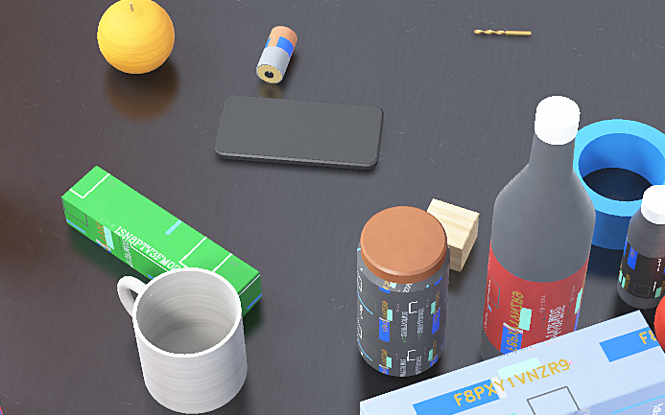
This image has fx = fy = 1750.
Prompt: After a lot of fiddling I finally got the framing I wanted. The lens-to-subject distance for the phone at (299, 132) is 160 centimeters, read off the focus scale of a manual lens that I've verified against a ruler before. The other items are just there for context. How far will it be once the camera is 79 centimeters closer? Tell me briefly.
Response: That comes to 81 centimeters.

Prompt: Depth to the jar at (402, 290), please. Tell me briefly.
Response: 134 centimeters.

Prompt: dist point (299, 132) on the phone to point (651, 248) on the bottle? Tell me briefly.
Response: It comes to 36 centimeters.

